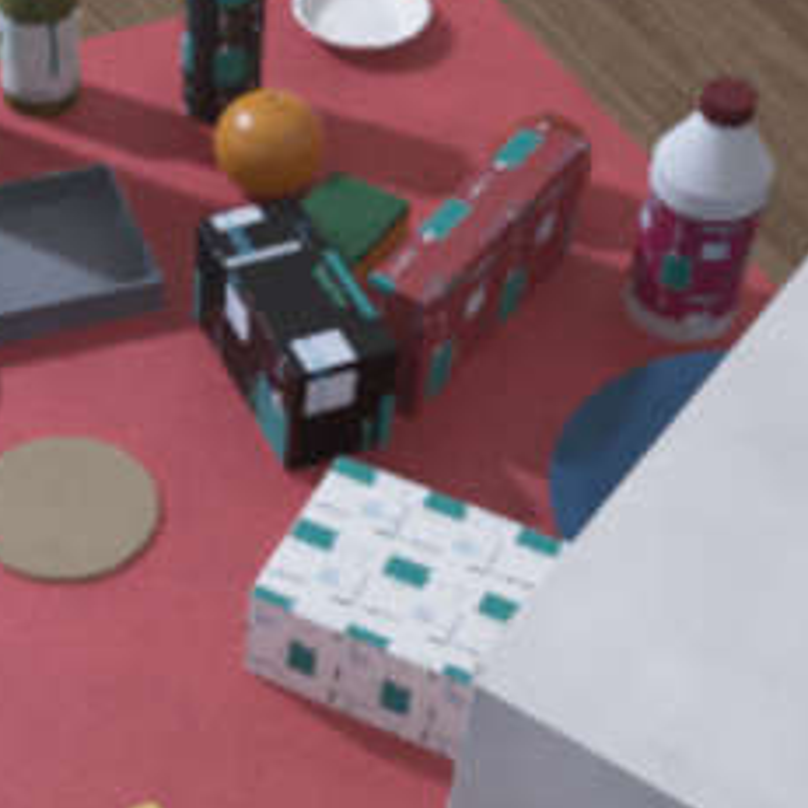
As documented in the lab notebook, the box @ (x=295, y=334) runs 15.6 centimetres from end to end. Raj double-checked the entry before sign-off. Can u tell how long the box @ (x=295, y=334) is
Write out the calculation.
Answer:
True size = 15.6 cm, as given
So the length is 15.6 cm.
